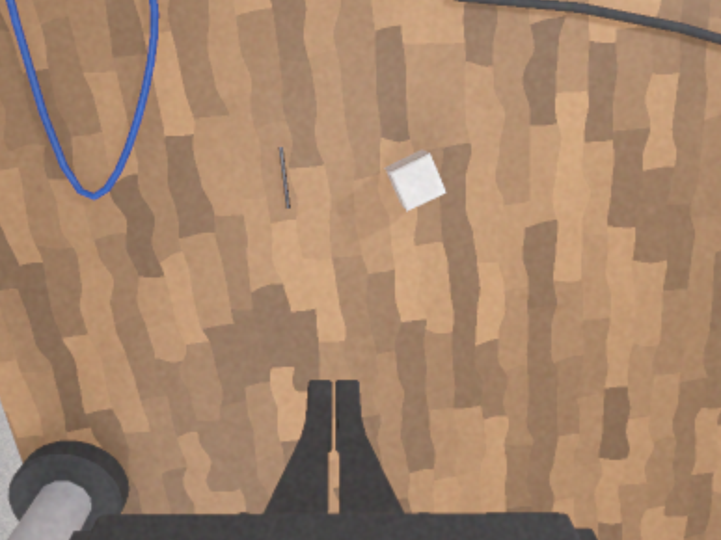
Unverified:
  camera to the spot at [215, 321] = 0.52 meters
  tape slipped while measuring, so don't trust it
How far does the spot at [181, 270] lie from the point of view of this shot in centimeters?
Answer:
~38.1 cm.
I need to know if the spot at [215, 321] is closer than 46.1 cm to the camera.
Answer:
Yes.
